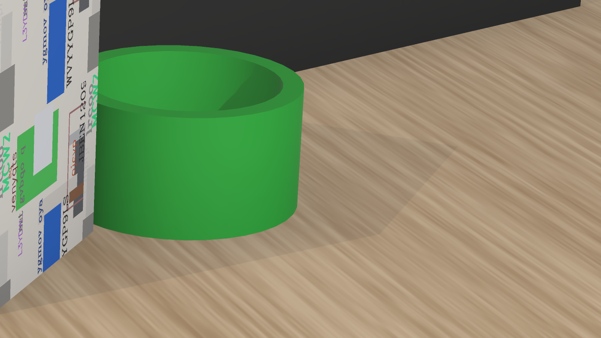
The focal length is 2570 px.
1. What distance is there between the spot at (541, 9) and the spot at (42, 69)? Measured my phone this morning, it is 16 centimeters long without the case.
44.5 centimeters
